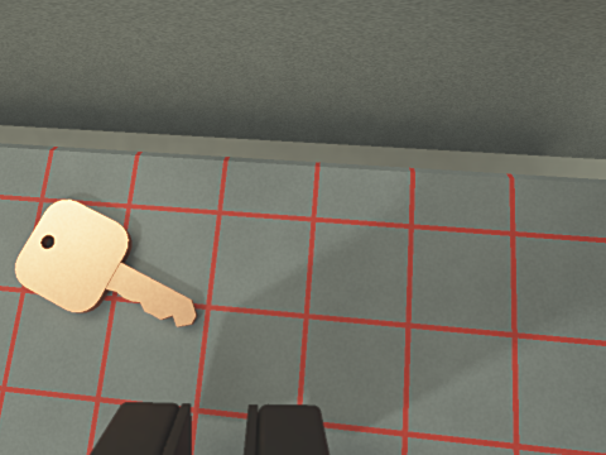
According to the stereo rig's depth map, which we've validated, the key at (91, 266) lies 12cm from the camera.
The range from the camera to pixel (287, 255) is 12cm.
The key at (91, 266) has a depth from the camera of 12cm.
